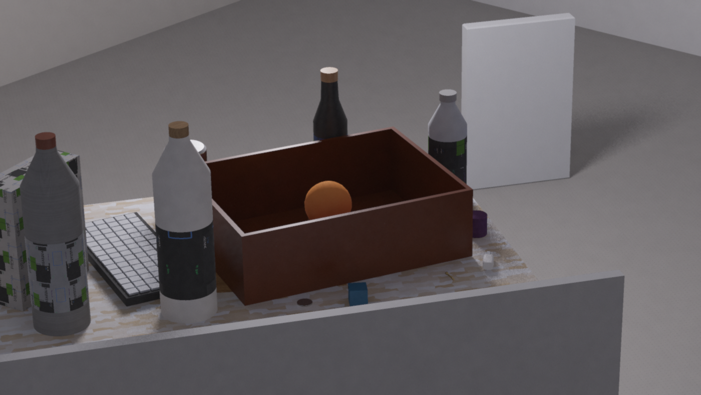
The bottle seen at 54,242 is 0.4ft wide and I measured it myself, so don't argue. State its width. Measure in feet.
0.4ft.
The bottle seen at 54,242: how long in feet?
About 1.5ft.
